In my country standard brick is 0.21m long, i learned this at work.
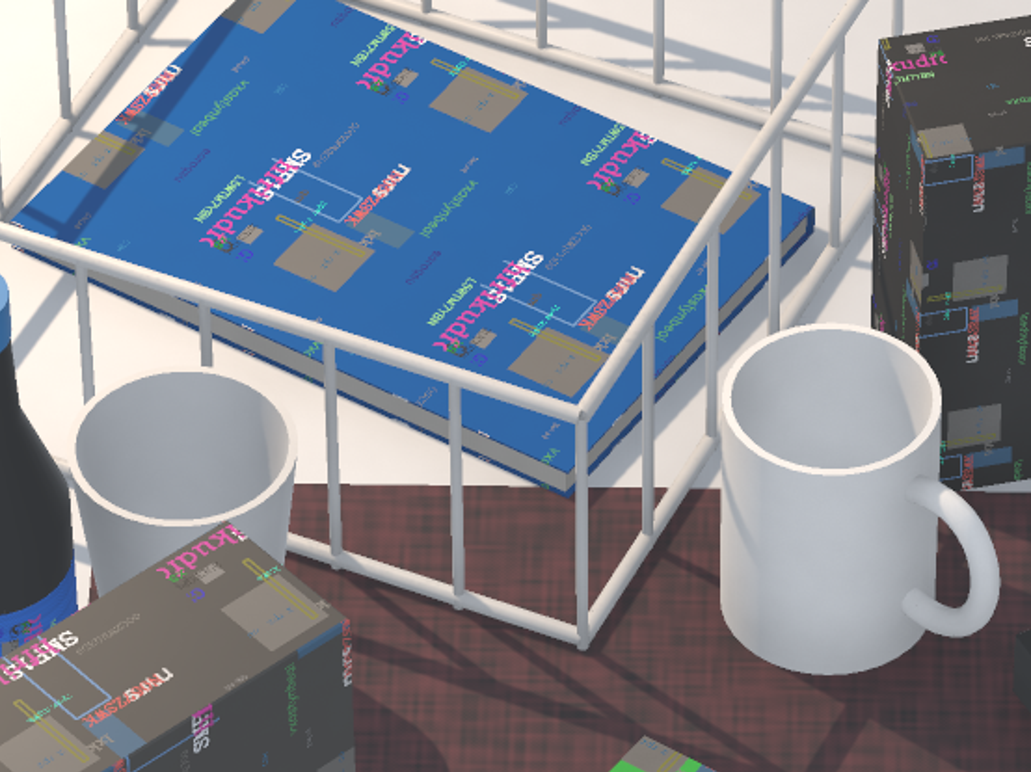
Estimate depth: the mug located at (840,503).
Approximately 2.86m.

